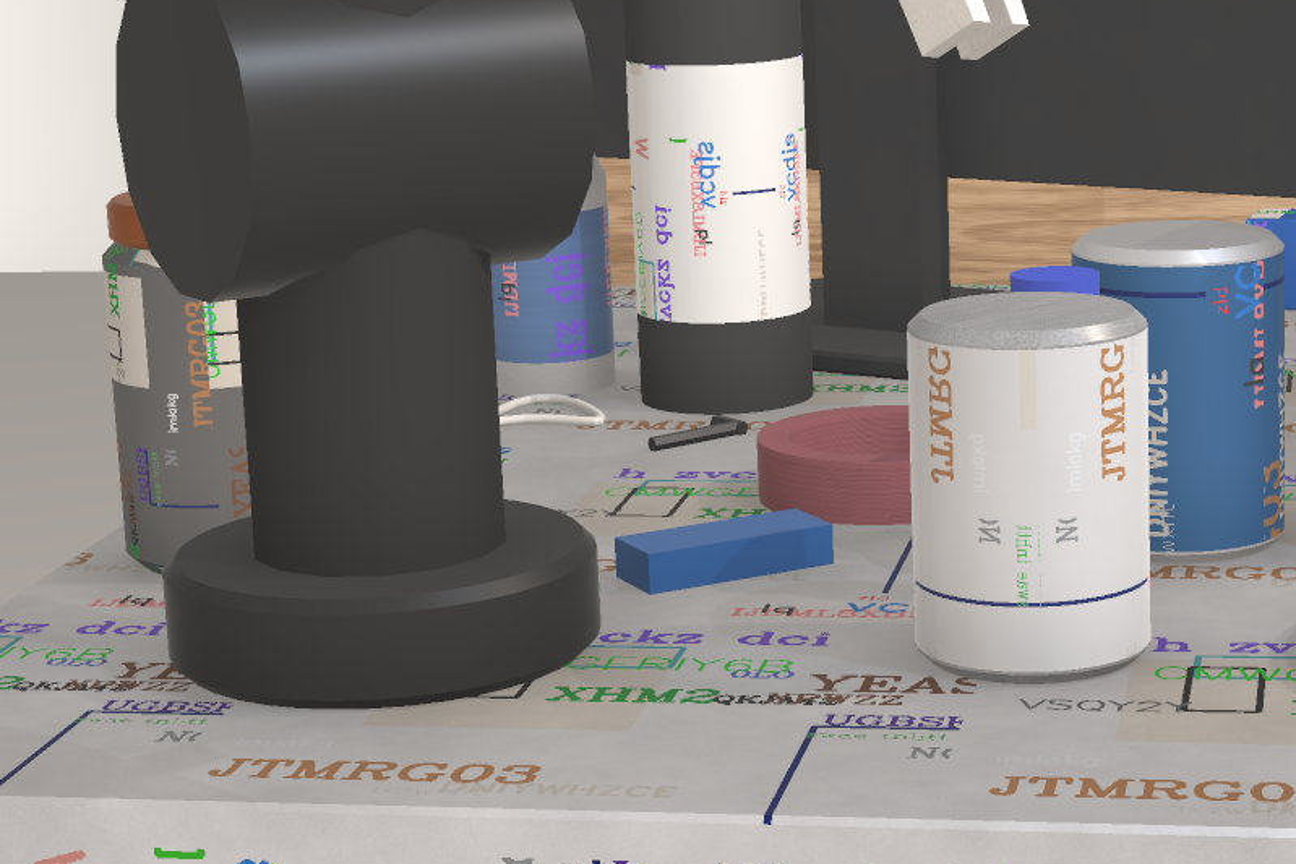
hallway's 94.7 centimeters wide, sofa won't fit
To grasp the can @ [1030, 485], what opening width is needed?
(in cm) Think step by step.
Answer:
Depth: about 97.2 cm
Opposite edges: (912, 489), (1147, 486)
Apparent span = sqrt((1147 - 912)^2 + (489 - 486)^2) = 235 px
Focal length: about 3170 px
Real span = depth * apparent span / focal length = 97.2 * 235 / 3170 = 7.2 cm
